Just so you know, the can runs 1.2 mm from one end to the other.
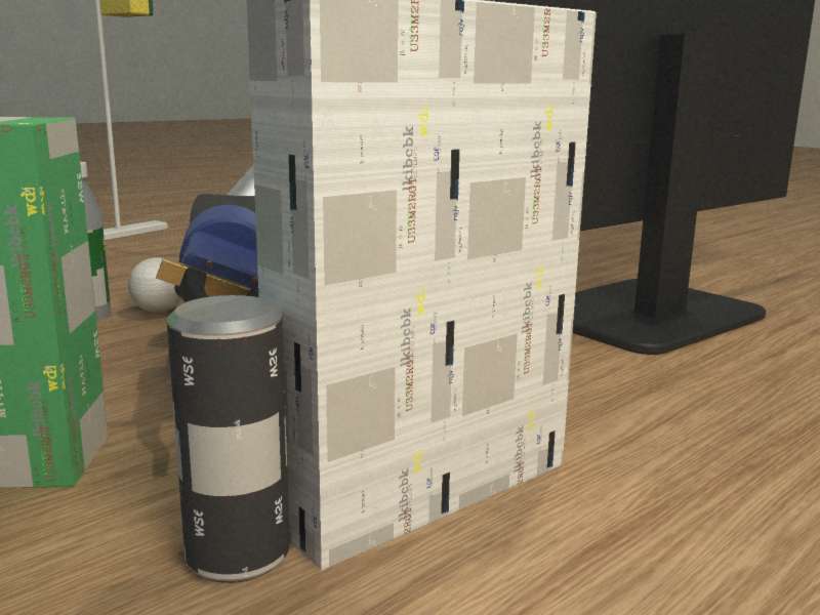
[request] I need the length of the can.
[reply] 1.2 mm can't be right. It looks like about 139 mm.
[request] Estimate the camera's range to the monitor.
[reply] 751 mm
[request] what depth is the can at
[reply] 362 mm
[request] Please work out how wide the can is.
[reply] 51 mm
